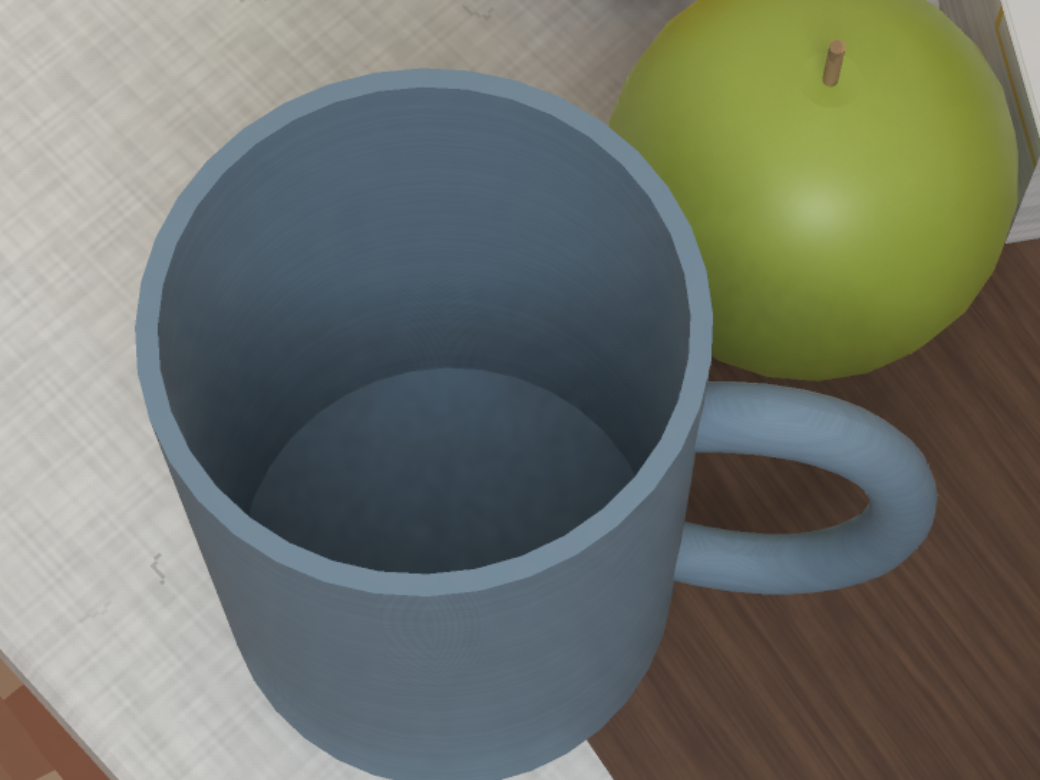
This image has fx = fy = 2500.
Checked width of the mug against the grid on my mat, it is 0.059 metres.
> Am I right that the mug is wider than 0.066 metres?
no
